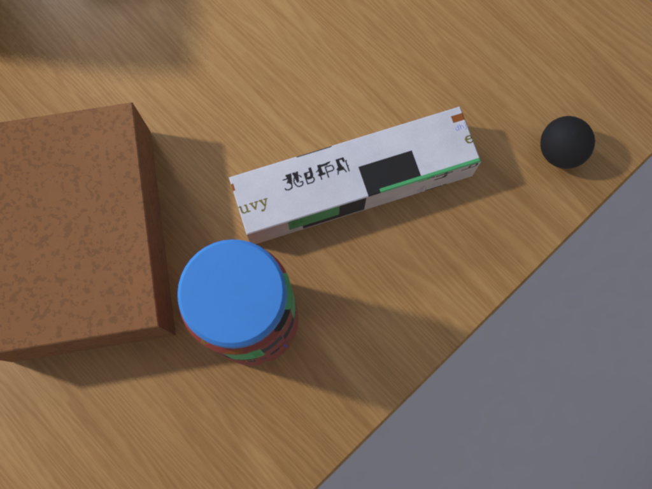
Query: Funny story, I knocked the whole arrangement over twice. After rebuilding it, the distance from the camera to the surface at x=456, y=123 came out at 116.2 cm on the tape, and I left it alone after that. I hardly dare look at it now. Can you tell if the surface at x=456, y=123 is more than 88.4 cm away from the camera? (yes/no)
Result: Yes
